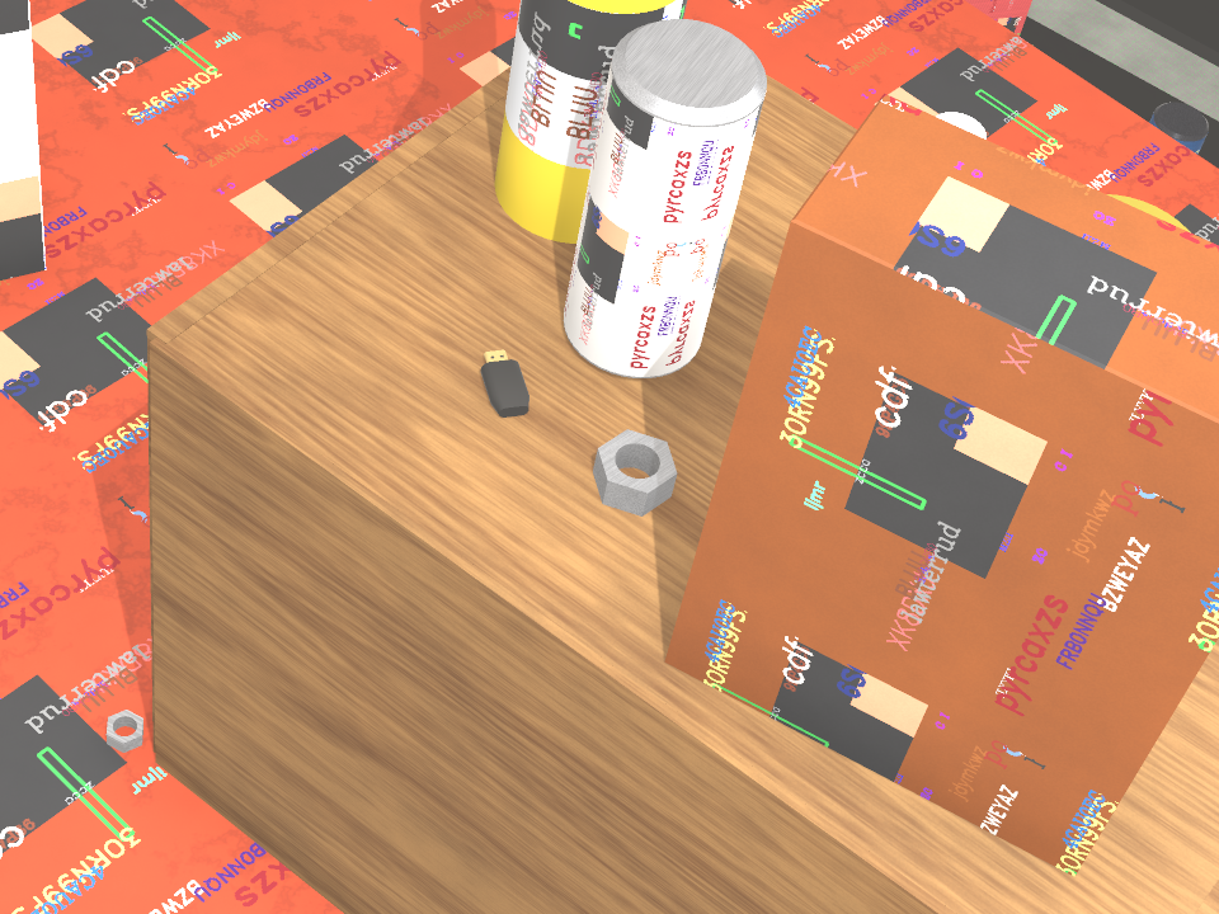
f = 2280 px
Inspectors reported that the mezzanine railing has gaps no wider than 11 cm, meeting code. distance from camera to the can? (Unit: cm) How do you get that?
Physical span ≈ 5.2 cm
Endpoints: (589, 180), (733, 217)
Span in pixels = sqrt((733 - 589)^2 + (217 - 180)^2) = 149 px
Depth = focal length * physical span / span in pixels = 2280 * 5.2 / 149 = 79.6 cm
